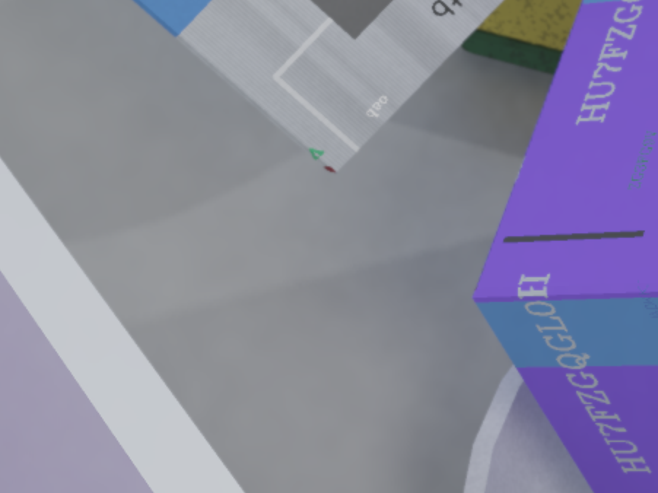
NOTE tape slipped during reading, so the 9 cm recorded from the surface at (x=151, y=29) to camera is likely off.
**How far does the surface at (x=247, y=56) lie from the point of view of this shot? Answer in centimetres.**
32 cm

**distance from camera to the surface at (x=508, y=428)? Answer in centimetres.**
34 cm

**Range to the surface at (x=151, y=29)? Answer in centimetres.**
48 cm

